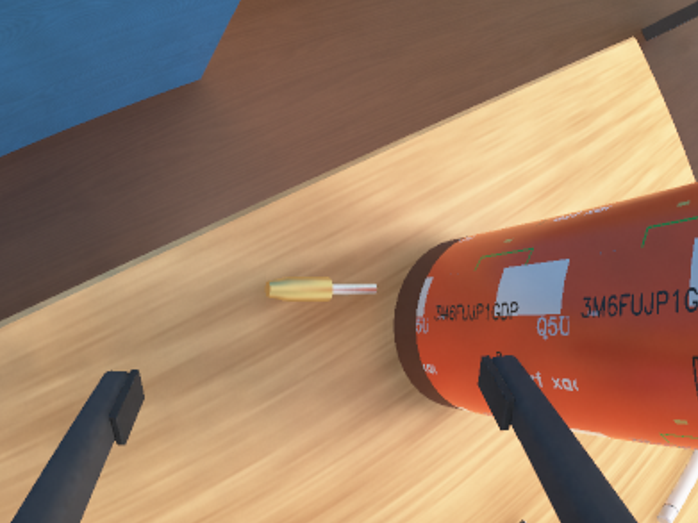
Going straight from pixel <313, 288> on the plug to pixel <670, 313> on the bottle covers 4.3 inches.
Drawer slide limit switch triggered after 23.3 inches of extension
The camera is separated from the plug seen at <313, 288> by 6.9 inches.
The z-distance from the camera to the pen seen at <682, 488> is 10.4 inches.
